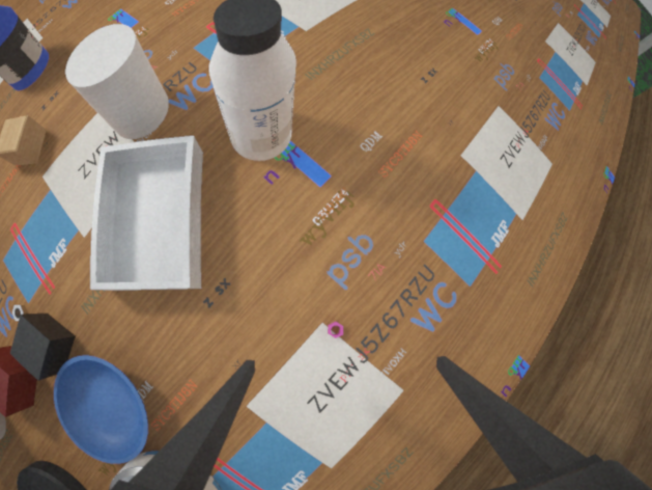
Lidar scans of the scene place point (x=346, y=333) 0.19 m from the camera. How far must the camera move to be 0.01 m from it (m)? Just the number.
0.18

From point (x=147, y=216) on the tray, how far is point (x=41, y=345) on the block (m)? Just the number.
0.105

